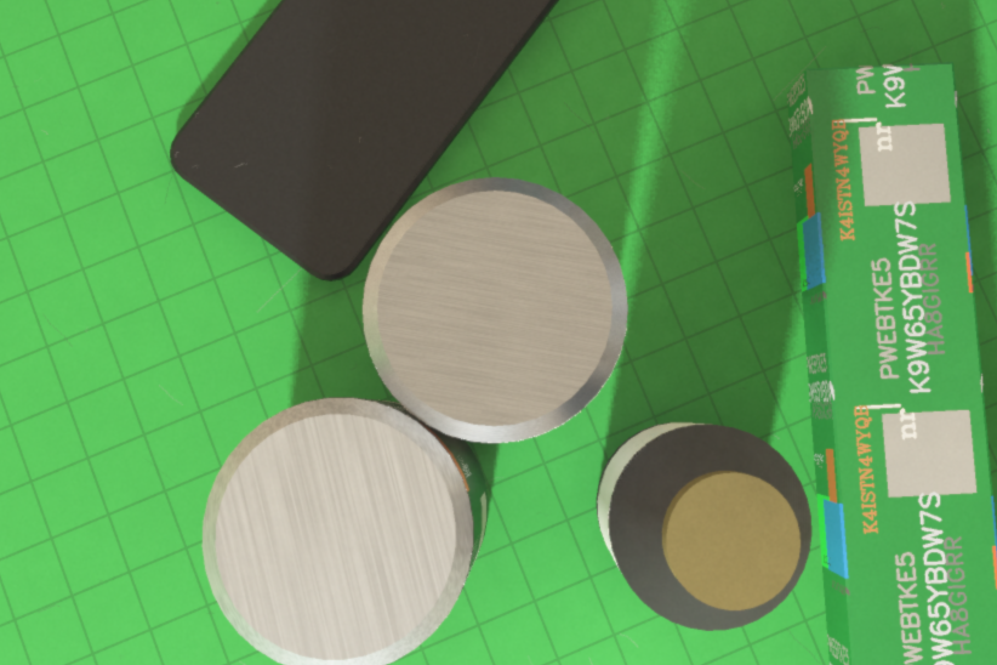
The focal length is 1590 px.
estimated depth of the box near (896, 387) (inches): 18.6
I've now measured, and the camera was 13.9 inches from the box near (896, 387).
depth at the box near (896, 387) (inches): 13.9
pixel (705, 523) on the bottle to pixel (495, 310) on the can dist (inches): 2.2
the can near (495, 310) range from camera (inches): 11.6
